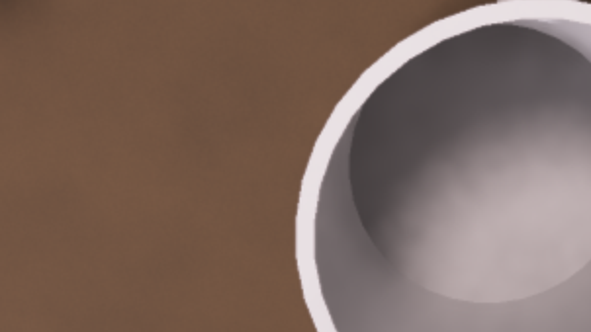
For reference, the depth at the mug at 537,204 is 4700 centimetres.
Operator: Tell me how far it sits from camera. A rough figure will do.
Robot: Roughly 21 centimetres. The 4700 centimetres figure must have the wrong number or unit.
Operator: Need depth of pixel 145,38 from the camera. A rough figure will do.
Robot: 22 centimetres.
